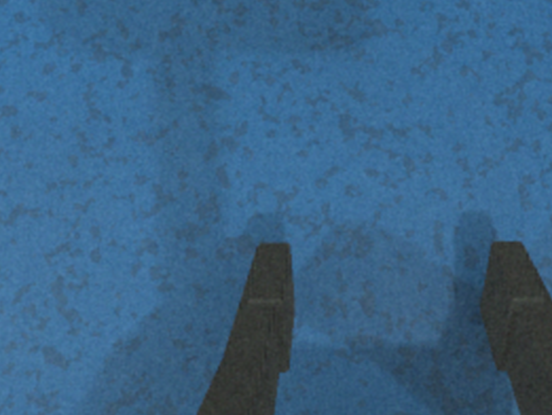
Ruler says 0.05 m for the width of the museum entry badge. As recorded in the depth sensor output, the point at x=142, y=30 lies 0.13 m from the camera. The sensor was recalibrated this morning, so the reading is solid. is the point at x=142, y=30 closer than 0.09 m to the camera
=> No
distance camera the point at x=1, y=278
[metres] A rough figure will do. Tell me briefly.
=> 0.13 m.
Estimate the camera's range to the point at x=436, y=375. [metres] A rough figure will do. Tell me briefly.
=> 0.12 m from the camera.
